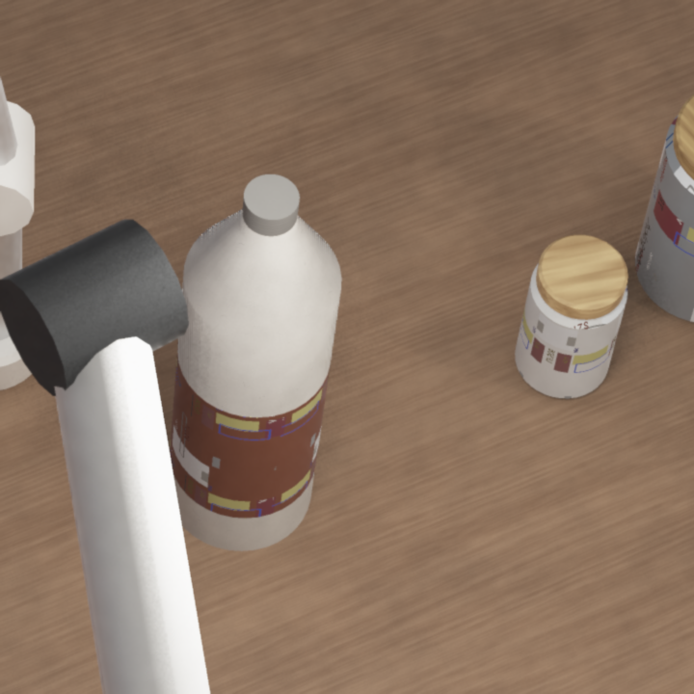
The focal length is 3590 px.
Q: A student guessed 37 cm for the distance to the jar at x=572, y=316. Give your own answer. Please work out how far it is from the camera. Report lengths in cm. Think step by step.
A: True size ≈ 5.9 cm
Opposite edges: (525, 306), (619, 326)
Size in the image = √((619 - 525)² + (326 - 306)²) = 96 px
Depth = focal length × true size / size in the image = 3590 × 5.9 / 96 = 220.6 cm
